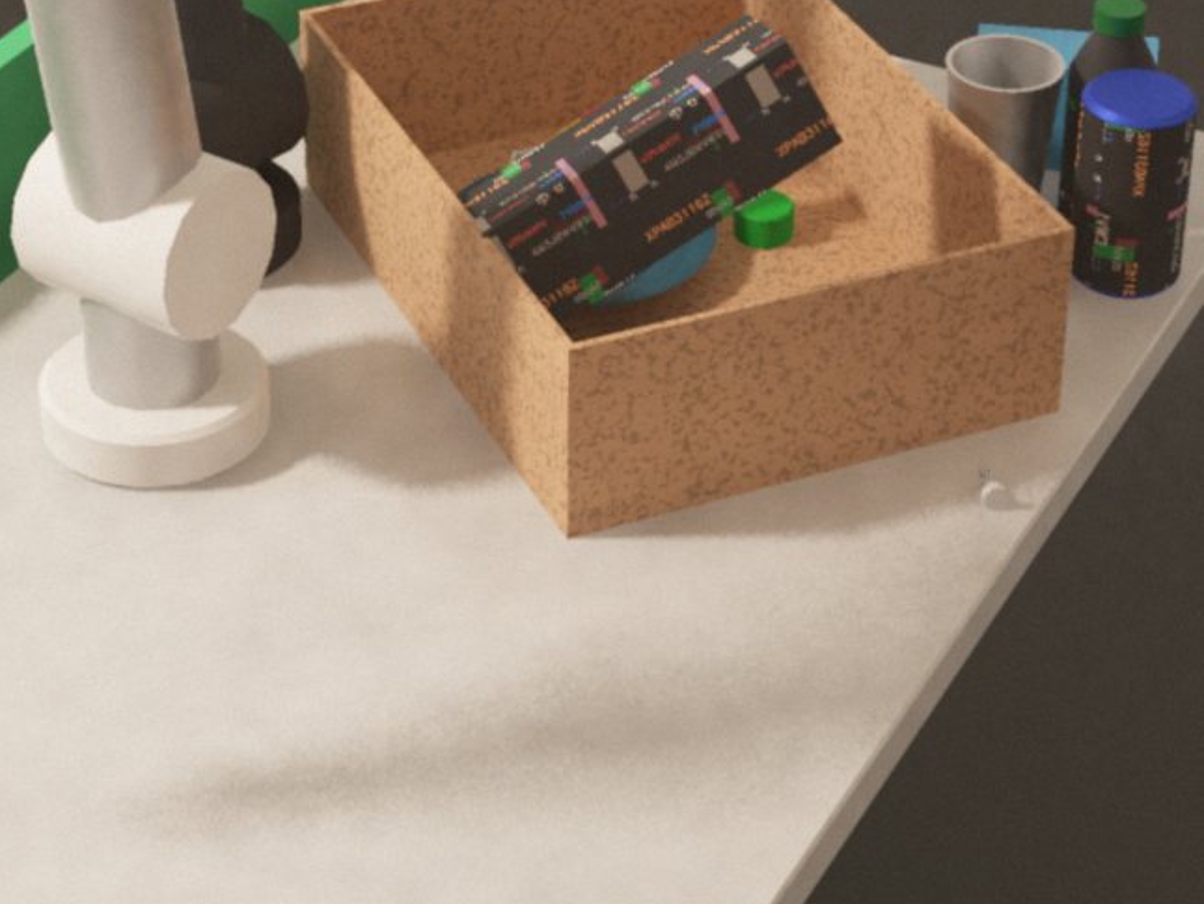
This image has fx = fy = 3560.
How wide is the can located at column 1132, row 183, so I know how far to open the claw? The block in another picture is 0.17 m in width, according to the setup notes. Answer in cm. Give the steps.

Depth ~ 205.9 cm
Edge pixels: (1076, 178), (1187, 188)
Apparent size = sqrt((1187 - 1076)**2 + (188 - 178)**2) = 111 px
Real size = depth * apparent size / focal length = 205.9 * 111 / 3560 = 6.4 cm
